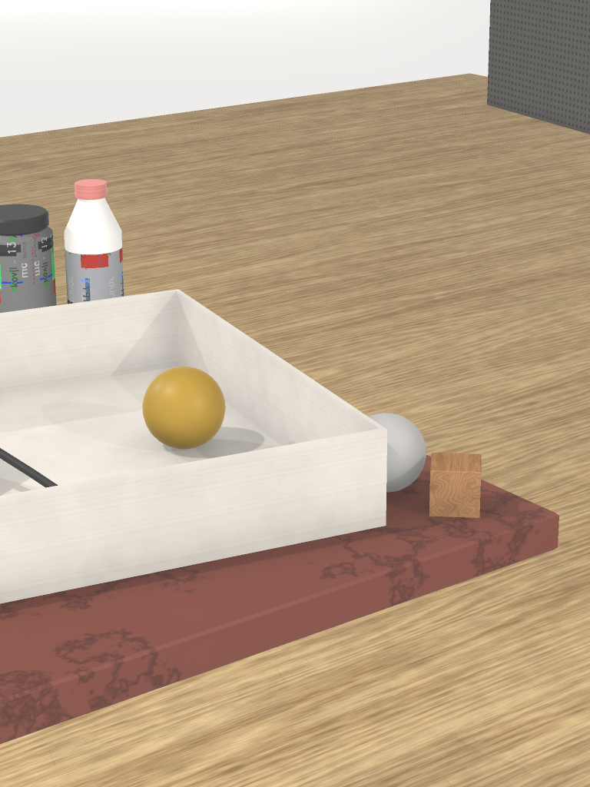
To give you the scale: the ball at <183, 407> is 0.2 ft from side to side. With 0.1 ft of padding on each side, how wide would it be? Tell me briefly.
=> It works out to 0.4 ft.
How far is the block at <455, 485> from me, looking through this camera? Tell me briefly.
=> Relative to the camera, the block at <455, 485> sits at a depth of 3.9 ft.
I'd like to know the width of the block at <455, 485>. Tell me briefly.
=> In reality, the block at <455, 485> is 0.1 ft wide.
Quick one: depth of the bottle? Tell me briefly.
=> The bottle has a depth from the camera of 5 ft.
